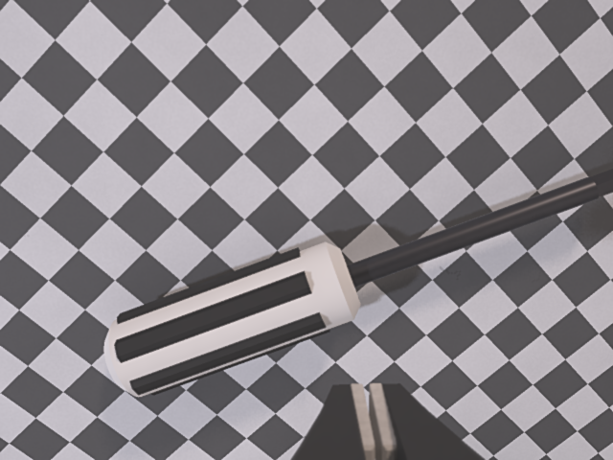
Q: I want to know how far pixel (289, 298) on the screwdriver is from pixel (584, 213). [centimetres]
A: Approximately 8.7cm.
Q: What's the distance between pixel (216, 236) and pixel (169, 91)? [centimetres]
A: 3.9cm or so.
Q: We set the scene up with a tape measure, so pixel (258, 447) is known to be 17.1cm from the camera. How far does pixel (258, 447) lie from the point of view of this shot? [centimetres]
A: Based on your figure, 17.1cm.
